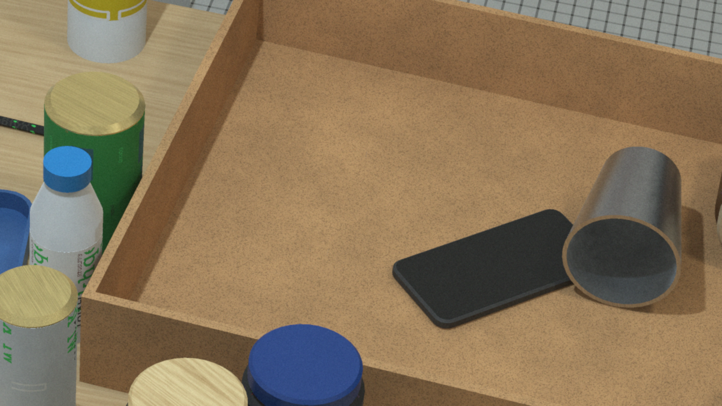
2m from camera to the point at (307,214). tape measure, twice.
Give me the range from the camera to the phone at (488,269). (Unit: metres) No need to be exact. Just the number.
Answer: 2
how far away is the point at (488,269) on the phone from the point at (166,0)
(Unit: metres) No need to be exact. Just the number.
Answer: 1.6
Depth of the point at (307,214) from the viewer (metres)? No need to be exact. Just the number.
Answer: 2
